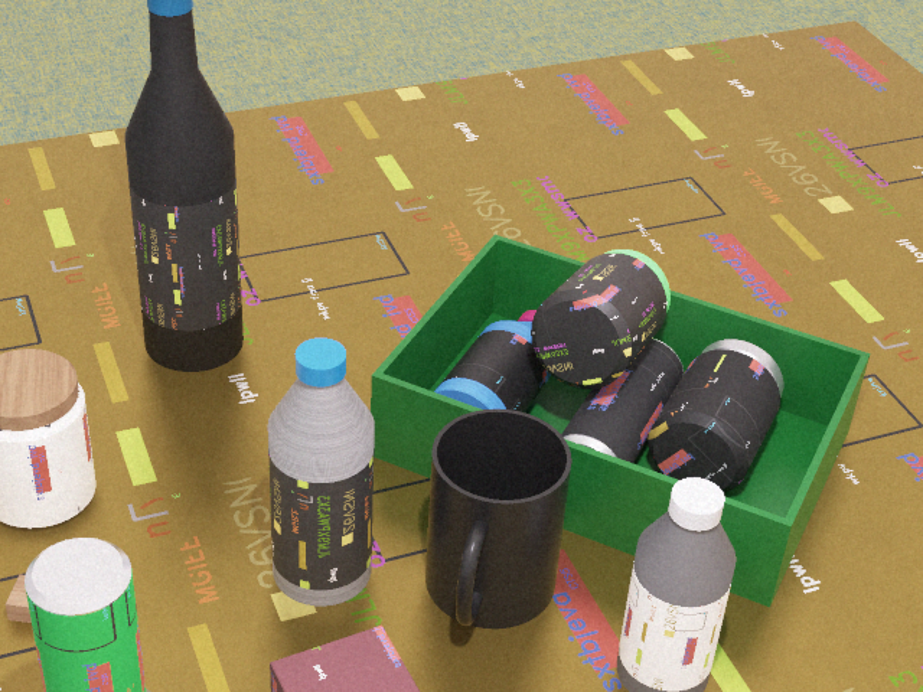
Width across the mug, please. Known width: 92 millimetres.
92 millimetres

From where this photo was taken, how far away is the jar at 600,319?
~1140 millimetres

